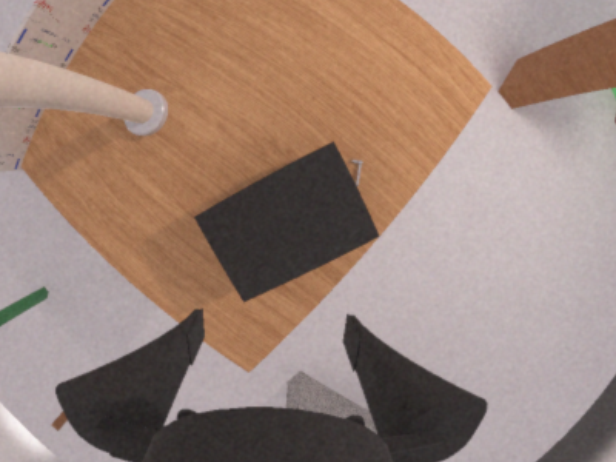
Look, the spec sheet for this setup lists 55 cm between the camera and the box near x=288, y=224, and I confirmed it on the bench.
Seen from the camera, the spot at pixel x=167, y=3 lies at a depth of 54.7 cm.
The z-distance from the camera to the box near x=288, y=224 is 55 cm.
